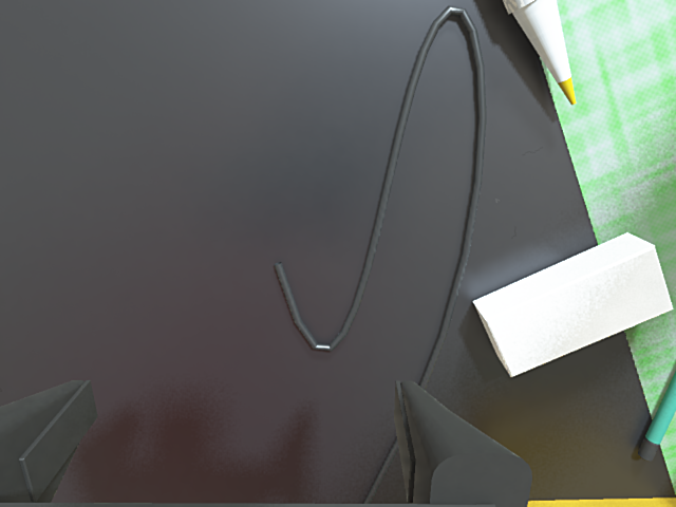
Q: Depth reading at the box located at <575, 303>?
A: Approximately 0.207 m.
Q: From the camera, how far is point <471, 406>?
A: Estimated at 0.249 m.
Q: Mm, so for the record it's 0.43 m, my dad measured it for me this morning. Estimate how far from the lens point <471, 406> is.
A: 0.43 m.
